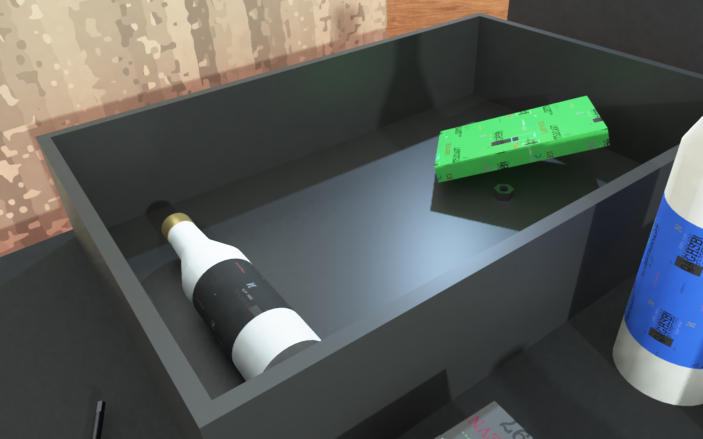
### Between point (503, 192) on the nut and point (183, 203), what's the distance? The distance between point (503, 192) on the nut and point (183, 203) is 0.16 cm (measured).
I think there's been a mix-up: it looks like 36.2 cm, not 0.16 cm.

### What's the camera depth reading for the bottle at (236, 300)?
43 cm.

